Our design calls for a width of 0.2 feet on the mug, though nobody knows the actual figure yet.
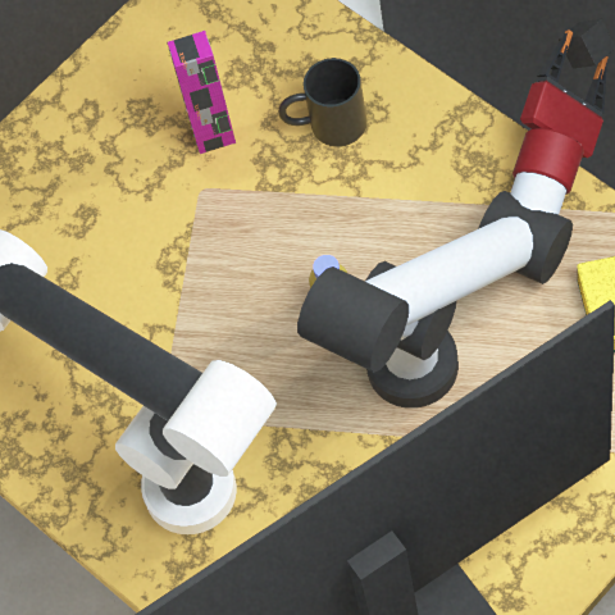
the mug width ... 0.3 feet
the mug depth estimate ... 9.3 feet
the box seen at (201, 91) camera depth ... 8.8 feet
